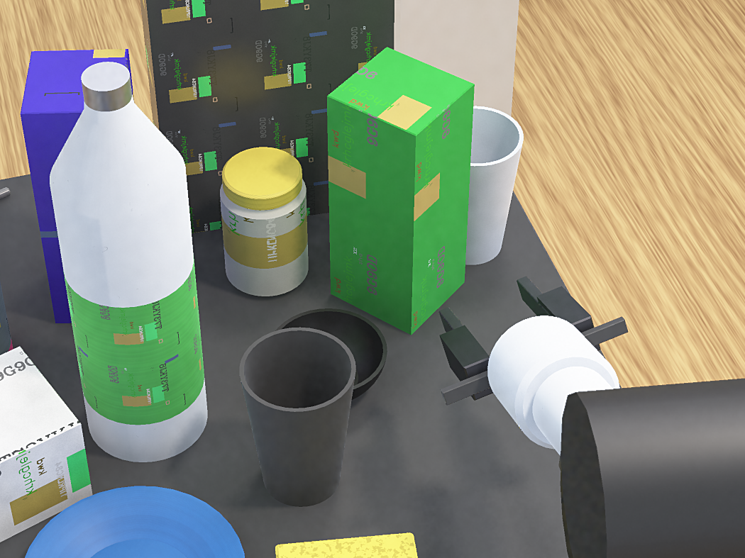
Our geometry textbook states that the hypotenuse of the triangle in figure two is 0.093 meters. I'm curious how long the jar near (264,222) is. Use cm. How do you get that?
Distance from the camera ≈ 137.9 cm
Edges: (261, 147), (266, 296)
Span in the image = √((266 - 261)² + (296 - 147)²) = 149 px
Focal length ≈ 1790 px
Physical span = distance from the camera · span in the image / focal length = 137.9 · 149 / 1790 = 11.5 cm
